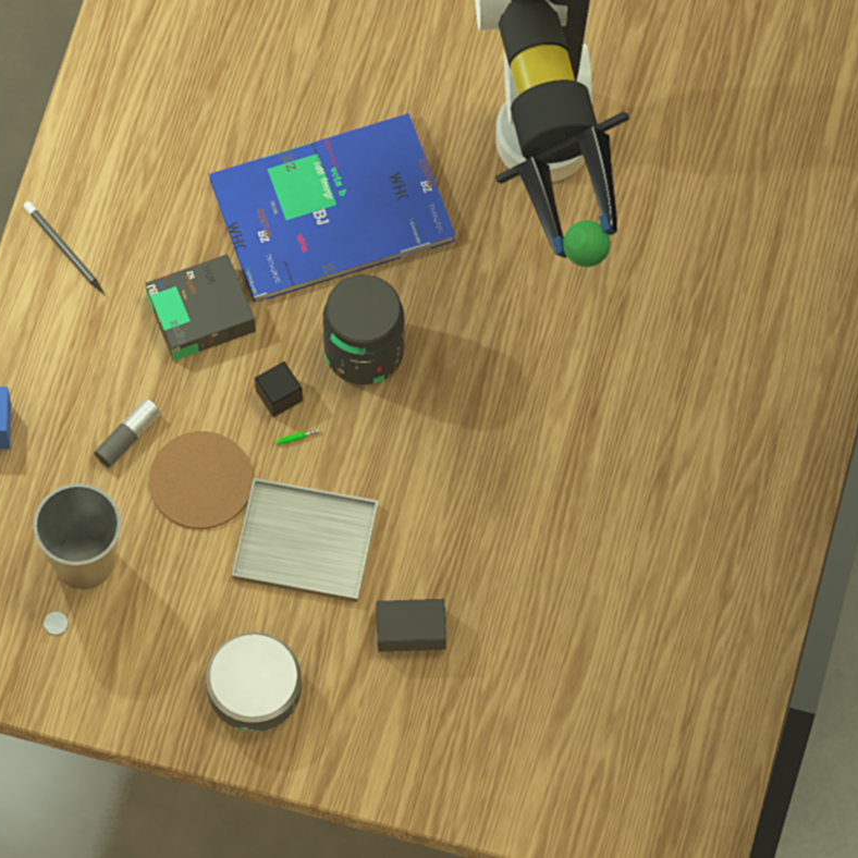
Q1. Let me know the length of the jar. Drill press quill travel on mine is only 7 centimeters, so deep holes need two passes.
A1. 11 centimeters, roughly.

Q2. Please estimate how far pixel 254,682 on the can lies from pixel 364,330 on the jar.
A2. My estimate is 34 centimeters.

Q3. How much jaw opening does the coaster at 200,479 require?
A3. It measures about 9 centimeters.

